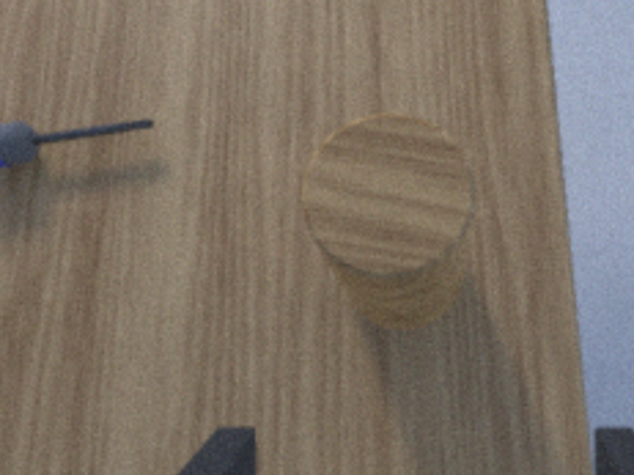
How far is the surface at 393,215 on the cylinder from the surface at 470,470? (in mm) 110 mm
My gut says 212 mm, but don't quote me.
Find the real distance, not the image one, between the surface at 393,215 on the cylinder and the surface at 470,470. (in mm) 110 mm
